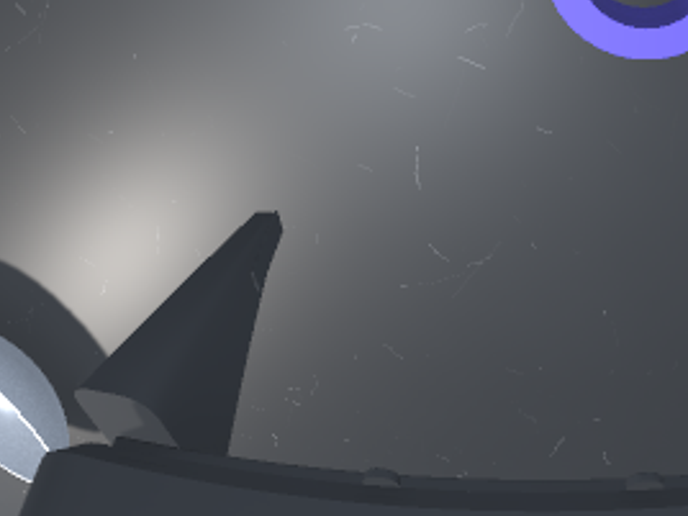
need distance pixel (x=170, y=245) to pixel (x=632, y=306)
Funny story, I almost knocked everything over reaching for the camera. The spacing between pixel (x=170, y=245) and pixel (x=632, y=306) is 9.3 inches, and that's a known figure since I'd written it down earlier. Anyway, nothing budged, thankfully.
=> From what you told me, 9.3 inches.
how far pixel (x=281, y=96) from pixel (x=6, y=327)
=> I get 14 inches.
